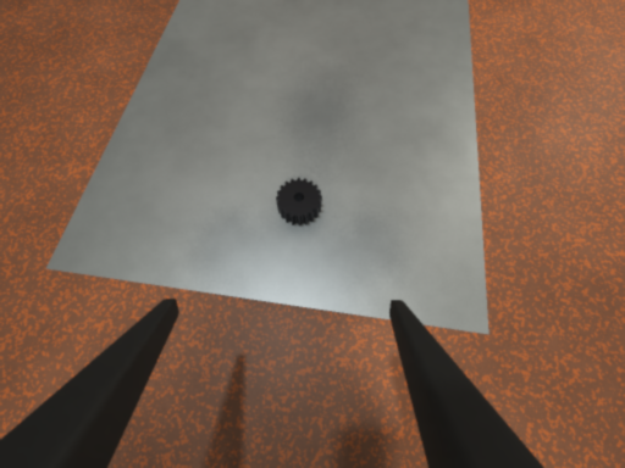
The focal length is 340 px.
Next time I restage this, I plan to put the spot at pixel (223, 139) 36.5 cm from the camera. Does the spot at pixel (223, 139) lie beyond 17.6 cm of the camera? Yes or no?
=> Yes.
